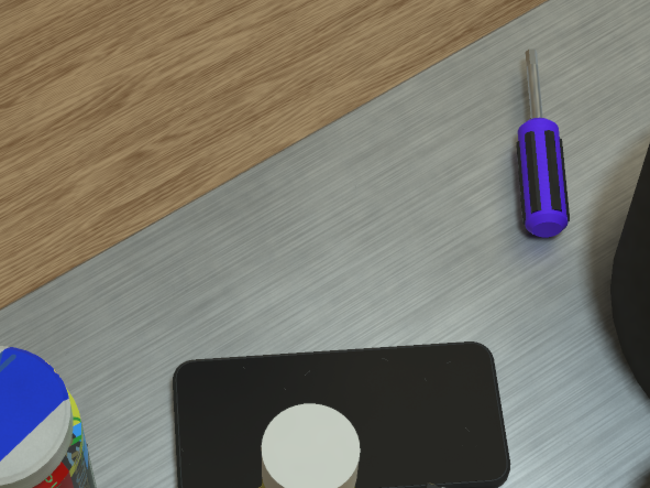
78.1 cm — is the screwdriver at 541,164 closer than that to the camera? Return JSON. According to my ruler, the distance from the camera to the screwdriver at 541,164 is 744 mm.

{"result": true}

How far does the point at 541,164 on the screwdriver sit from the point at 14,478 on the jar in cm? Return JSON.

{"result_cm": 30.9}

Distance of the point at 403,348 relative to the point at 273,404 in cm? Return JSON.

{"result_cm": 6.2}

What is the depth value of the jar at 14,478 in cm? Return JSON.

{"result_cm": 53.5}

